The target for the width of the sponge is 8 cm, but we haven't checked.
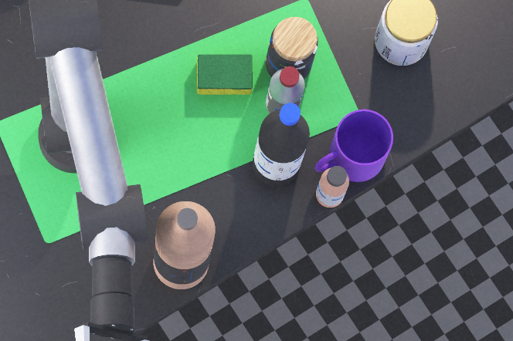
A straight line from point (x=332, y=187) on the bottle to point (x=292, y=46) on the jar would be 23 cm long.
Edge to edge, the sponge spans 9 cm.
